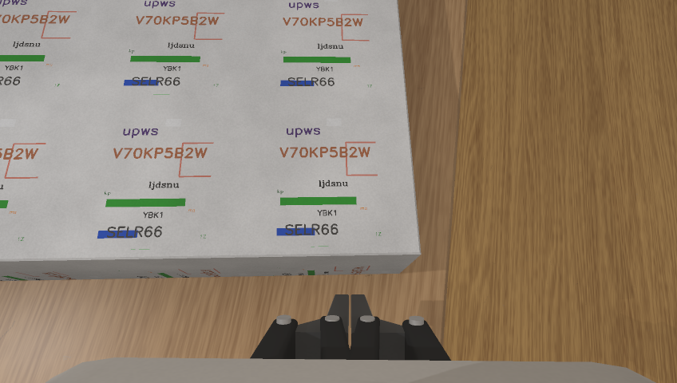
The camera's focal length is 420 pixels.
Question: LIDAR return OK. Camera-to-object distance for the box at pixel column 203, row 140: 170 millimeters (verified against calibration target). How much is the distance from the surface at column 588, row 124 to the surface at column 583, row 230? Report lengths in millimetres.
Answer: 244 millimeters

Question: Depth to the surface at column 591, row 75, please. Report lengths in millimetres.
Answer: 963 millimeters

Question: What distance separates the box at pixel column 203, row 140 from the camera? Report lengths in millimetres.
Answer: 170 millimeters

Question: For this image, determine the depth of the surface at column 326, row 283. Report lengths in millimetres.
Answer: 199 millimeters

